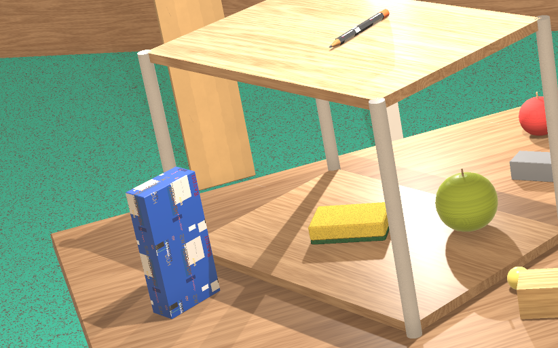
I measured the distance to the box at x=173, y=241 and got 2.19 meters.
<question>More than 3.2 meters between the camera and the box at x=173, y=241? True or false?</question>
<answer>false</answer>
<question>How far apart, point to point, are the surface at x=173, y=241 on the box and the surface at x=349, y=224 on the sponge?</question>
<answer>about 0.27 meters</answer>
